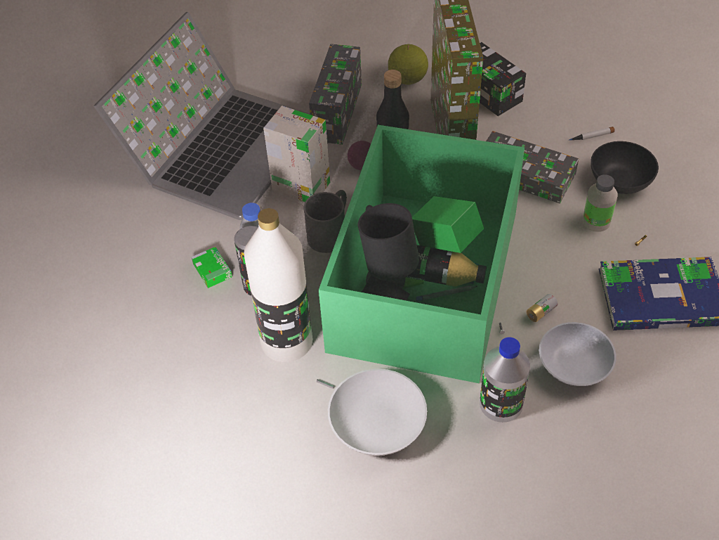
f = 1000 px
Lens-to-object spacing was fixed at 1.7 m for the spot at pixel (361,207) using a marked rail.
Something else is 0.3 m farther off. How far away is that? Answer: 2 m.
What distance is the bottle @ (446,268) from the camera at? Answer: 1.66 m.
